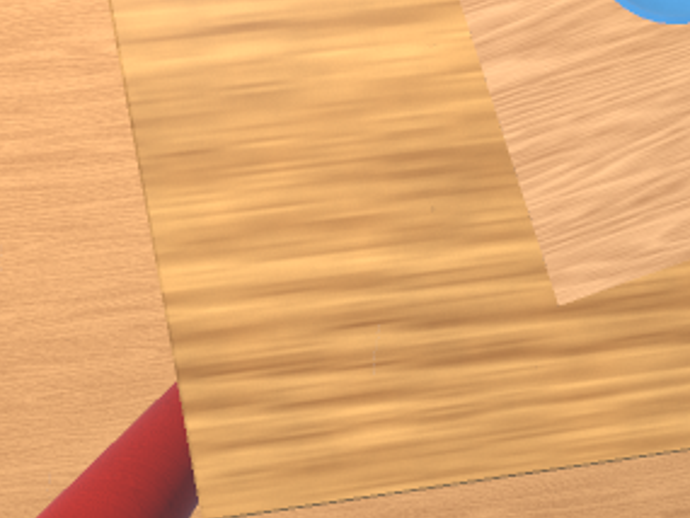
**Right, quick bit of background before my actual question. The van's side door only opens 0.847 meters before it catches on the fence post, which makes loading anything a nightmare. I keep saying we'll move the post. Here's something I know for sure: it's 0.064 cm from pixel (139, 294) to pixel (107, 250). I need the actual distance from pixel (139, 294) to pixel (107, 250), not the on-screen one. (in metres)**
0.064 cm can't be right. It looks like about 0.064 meters.

